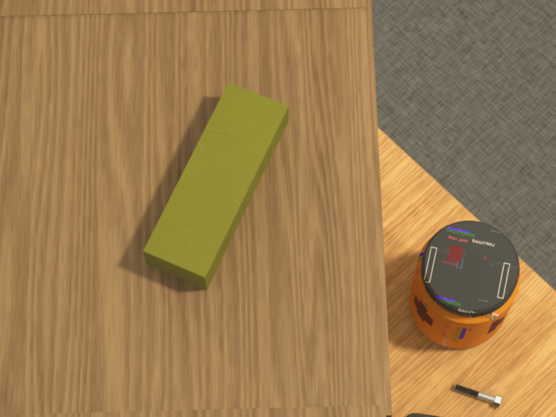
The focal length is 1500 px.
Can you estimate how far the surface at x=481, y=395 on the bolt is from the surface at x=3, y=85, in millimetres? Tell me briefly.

~507 mm

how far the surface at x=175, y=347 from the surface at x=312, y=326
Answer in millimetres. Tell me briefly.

81 mm or so.

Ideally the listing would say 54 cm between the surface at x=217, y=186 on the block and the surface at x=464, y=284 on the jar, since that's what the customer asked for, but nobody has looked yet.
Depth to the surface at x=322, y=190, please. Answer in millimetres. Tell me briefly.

The depth is 911 mm.

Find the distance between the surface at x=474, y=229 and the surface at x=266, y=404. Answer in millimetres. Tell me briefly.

approx 373 mm

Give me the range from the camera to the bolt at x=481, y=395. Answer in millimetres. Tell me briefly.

Maybe 1236 mm.

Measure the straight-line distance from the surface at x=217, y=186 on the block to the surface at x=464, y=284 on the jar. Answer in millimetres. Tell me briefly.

I'd say 345 mm.

